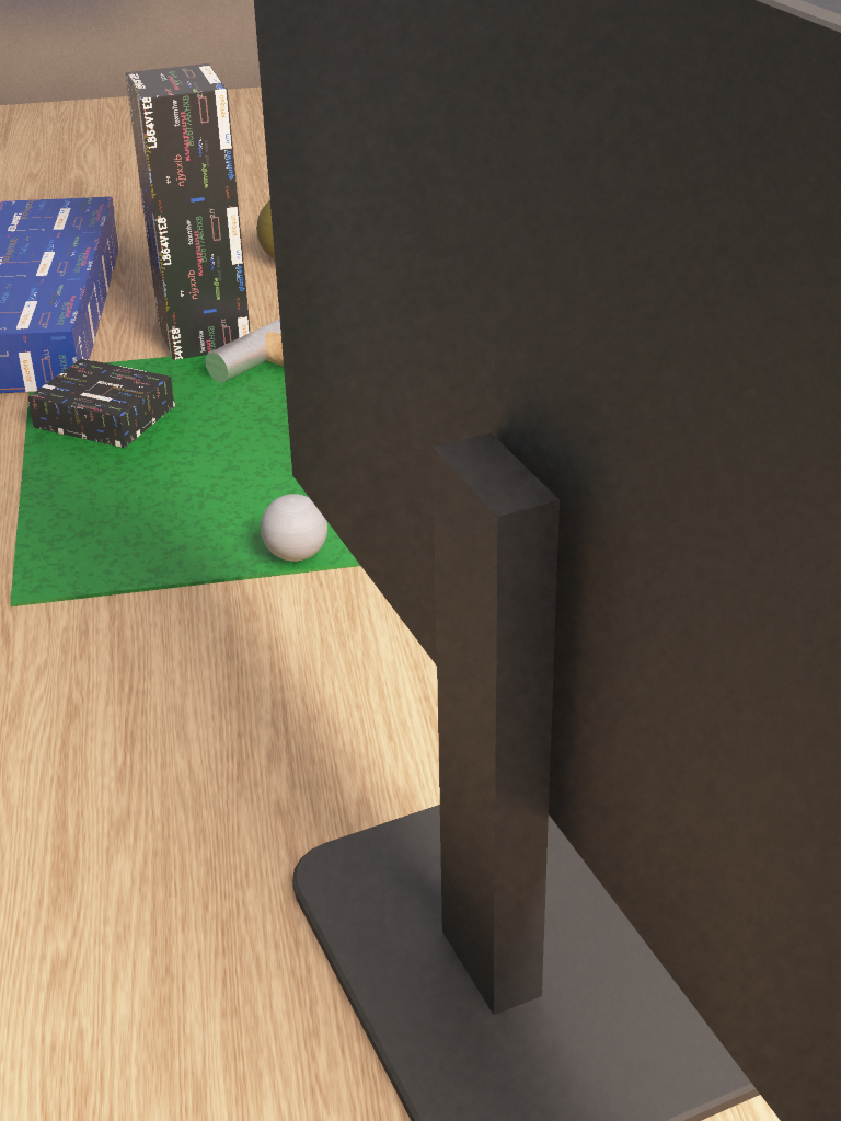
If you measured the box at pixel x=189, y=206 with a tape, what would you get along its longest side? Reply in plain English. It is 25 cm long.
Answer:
25 cm end to end.
